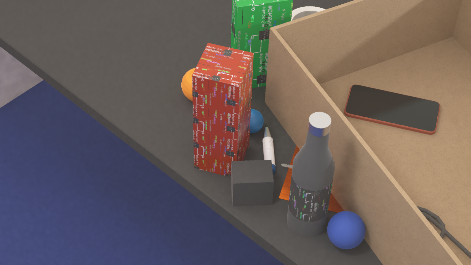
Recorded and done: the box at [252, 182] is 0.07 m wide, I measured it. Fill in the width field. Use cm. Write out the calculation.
Real size = 7.0 cm (as stated)
Answer: 7.0 cm
